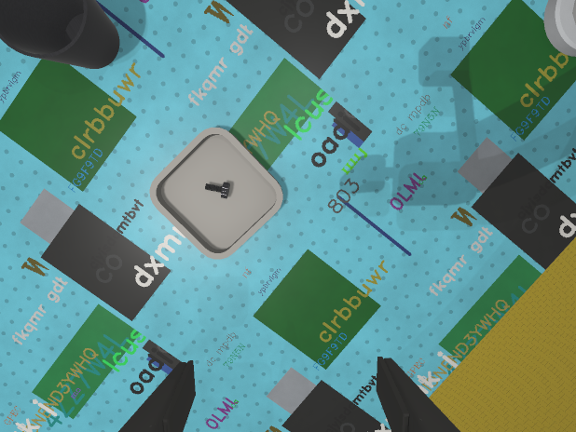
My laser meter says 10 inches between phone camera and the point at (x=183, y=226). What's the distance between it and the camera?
10 inches.
